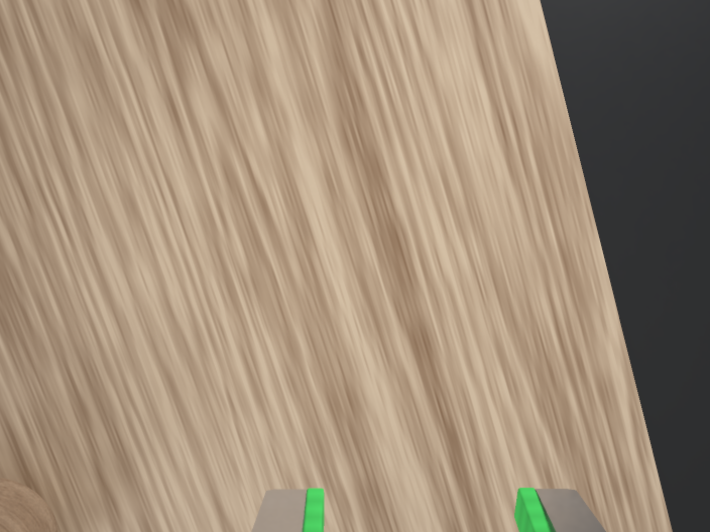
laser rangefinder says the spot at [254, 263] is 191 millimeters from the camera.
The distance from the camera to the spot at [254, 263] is 191 millimeters.
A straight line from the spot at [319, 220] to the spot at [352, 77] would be 47 millimeters long.
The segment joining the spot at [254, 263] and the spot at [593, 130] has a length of 119 millimeters.
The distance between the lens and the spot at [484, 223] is 192 millimeters.
